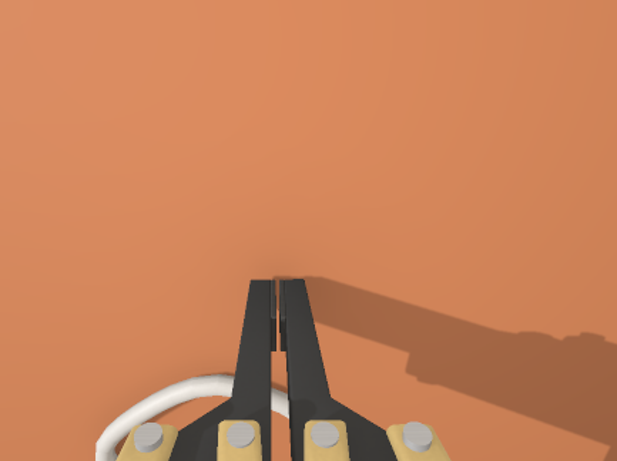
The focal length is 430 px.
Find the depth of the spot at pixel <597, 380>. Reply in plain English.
The distance from the camera to the spot at pixel <597, 380> is 14 centimeters.
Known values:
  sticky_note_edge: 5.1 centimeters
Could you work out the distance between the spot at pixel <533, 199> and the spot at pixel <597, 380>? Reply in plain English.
The 3D distance between the spot at pixel <533, 199> and the spot at pixel <597, 380> comes to 6.3 centimeters.
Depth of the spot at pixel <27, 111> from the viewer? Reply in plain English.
The camera is separated from the spot at pixel <27, 111> by 10.6 centimeters.
